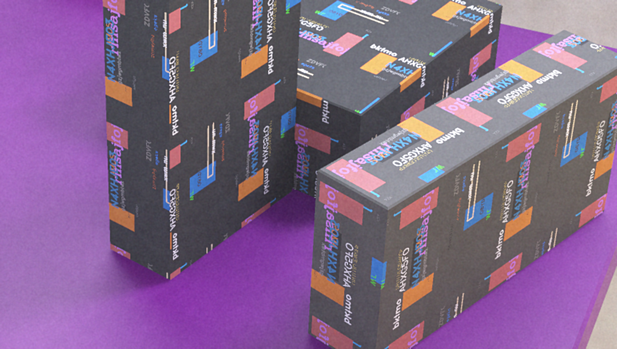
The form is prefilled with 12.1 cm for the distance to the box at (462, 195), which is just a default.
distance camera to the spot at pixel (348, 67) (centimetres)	82.8
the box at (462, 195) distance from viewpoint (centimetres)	71.8
